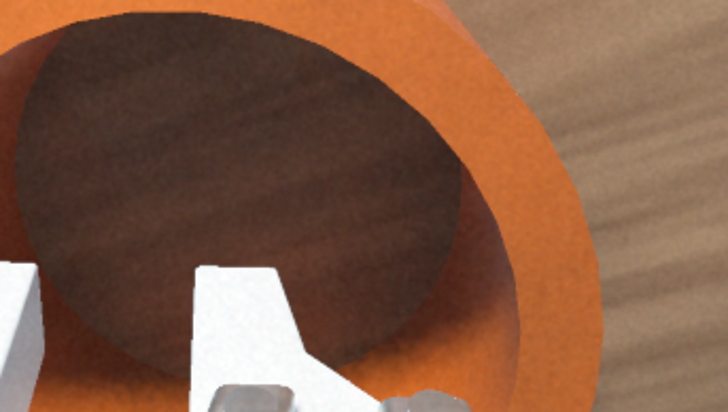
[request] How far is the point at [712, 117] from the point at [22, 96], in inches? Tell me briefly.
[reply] Around 4.2 inches.
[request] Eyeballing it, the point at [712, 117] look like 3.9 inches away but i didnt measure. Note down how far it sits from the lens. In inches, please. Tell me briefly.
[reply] 5.5 inches or so.
